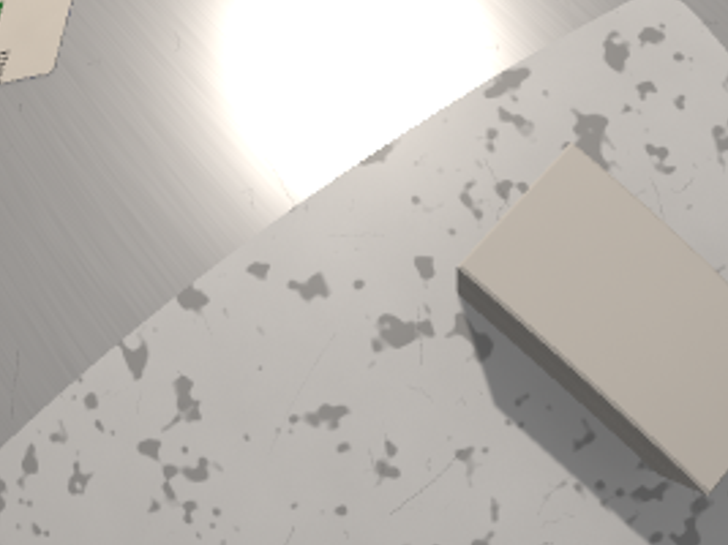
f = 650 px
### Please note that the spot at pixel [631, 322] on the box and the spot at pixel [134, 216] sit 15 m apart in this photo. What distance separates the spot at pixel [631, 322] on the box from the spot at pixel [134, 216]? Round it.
About 15 centimeters, going by the photo. Is 15 m a typo?

